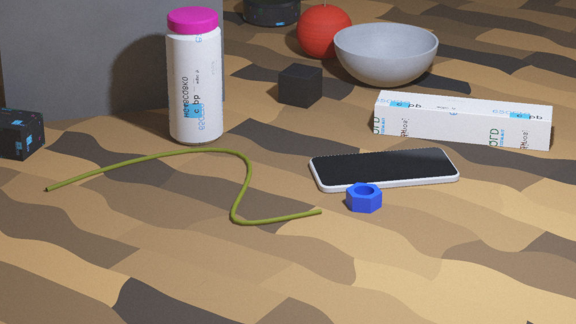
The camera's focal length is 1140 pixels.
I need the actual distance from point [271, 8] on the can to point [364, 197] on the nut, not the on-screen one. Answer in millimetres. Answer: 551 millimetres.
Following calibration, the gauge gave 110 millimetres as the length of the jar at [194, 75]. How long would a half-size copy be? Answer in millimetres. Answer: 55 millimetres.
